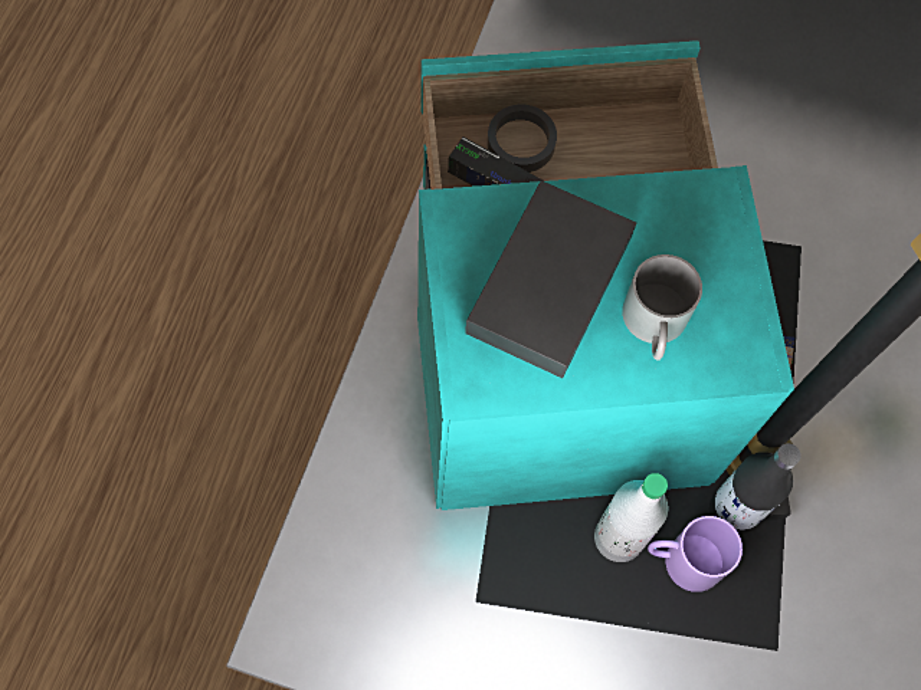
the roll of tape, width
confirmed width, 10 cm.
10 cm

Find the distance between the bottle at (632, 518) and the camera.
174 cm

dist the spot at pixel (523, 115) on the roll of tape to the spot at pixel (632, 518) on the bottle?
61 cm

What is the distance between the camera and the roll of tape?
186 cm

